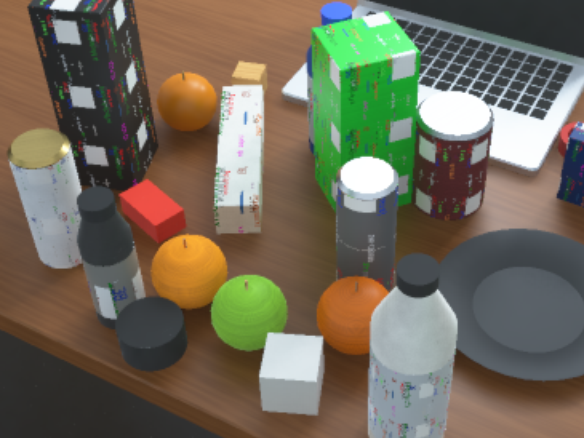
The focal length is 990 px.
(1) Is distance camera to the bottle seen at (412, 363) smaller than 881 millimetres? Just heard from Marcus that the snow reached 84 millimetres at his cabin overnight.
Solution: yes
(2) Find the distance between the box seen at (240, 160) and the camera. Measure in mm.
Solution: 994
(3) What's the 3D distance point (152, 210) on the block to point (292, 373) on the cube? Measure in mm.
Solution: 258
